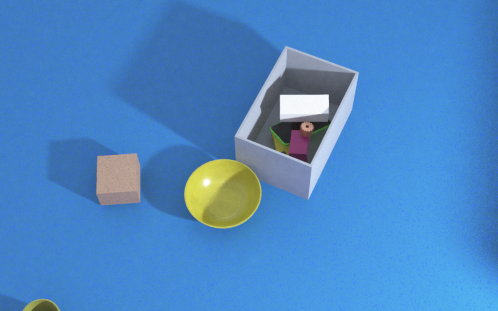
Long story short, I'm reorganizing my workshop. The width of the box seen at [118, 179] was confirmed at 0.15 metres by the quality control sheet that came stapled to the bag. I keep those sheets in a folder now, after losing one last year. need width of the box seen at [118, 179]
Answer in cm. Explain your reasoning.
Real size = 15.0 cm (as stated)
There's nothing to calculate: the width is 15.0 cm.
